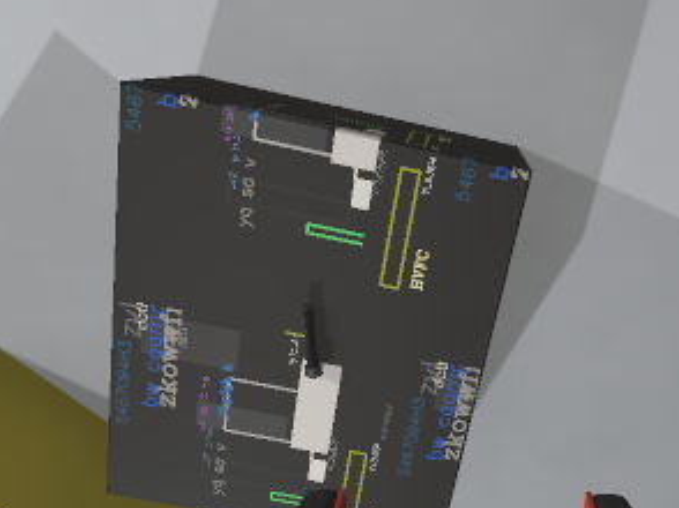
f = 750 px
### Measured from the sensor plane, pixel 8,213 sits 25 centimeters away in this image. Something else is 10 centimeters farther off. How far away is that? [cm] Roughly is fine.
35 centimeters

